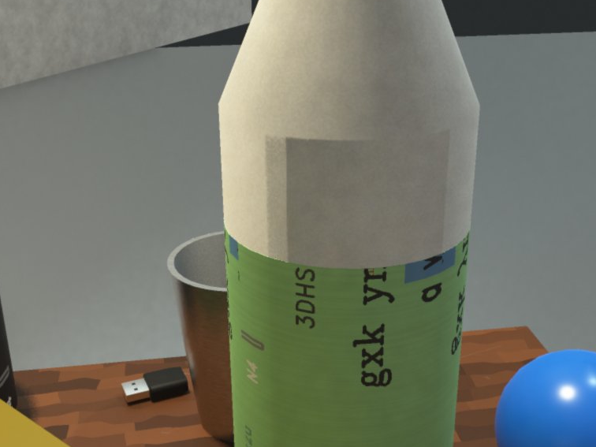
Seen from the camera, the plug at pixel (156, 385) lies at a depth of 419 mm.
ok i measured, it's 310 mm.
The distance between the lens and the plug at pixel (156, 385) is 310 mm.
